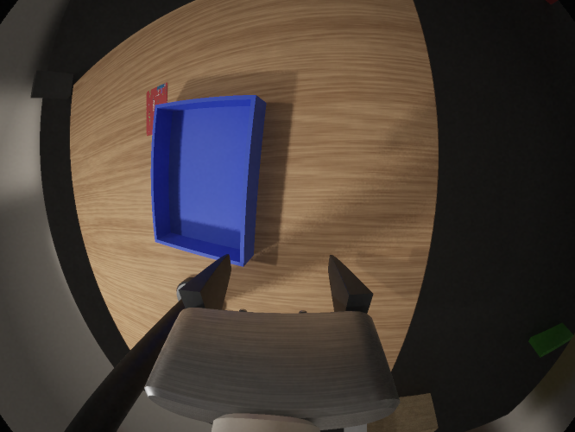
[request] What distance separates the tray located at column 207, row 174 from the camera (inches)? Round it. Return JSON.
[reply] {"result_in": 12}
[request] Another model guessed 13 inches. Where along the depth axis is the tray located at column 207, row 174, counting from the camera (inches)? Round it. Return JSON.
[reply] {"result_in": 12}
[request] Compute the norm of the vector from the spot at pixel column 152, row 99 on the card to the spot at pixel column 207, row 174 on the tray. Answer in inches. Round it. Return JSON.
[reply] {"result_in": 7}
